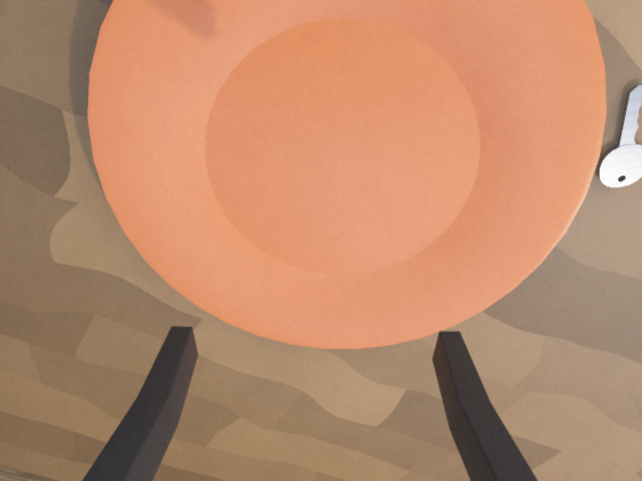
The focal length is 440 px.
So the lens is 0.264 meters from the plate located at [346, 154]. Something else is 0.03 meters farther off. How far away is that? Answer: 0.294 meters.
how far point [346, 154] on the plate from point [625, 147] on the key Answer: ~0.161 meters.
